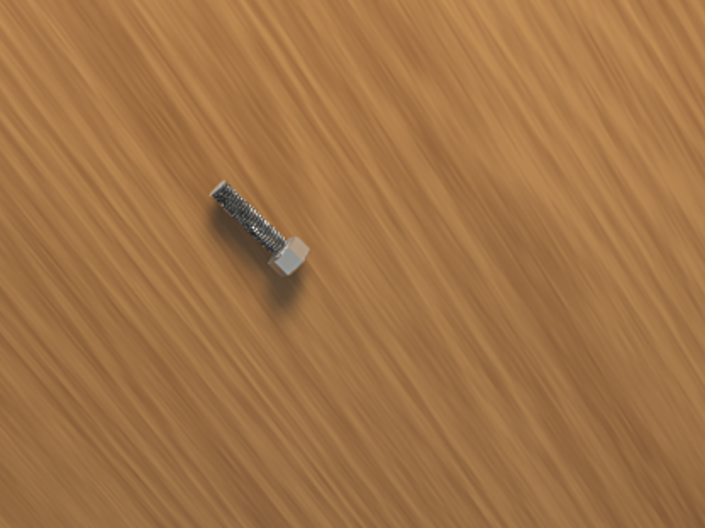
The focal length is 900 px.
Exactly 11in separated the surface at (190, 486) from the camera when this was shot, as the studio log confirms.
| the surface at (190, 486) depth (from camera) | 11in |
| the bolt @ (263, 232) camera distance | 9.8in |
